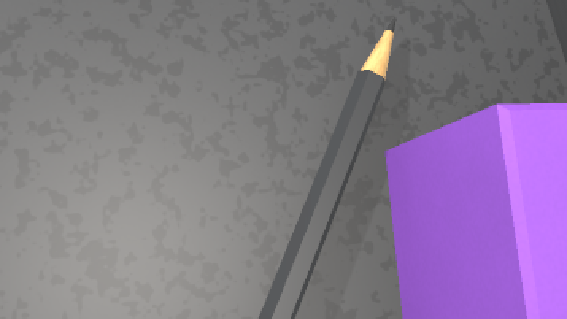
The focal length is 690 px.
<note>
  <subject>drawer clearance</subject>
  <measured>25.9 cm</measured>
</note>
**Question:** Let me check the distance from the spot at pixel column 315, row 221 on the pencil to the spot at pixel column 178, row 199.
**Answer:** ~2.9 cm

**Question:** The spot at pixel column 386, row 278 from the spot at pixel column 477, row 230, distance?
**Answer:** ~3.7 cm

